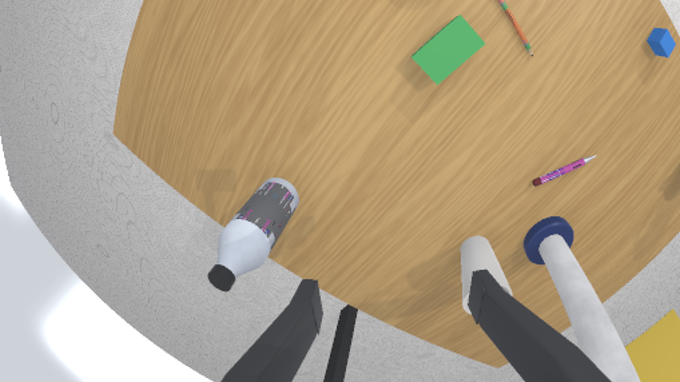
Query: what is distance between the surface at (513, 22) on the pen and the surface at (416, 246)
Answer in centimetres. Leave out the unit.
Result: 35.3
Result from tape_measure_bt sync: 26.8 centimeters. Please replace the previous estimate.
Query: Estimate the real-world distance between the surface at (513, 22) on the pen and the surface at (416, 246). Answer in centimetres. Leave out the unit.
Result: 26.8
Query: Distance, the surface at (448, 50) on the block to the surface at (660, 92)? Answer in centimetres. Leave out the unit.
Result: 28.1
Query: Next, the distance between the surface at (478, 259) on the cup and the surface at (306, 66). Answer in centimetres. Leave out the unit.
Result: 26.3
